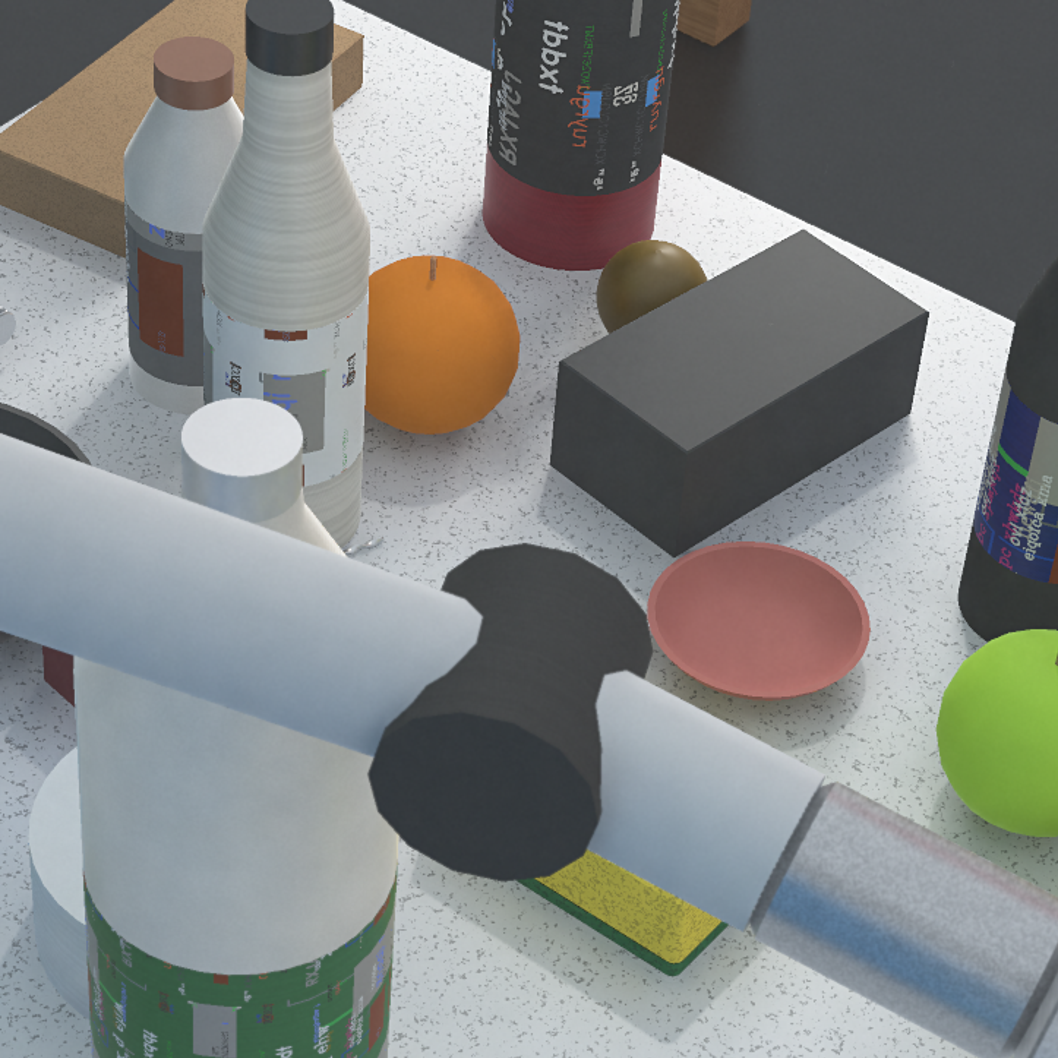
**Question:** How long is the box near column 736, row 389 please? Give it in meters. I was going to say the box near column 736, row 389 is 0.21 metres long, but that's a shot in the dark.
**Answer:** Around 0.15 metres.

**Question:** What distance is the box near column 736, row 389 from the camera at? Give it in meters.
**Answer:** Around 1.23 metres.

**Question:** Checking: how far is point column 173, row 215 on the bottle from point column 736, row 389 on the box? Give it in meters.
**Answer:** Around 0.23 metres.

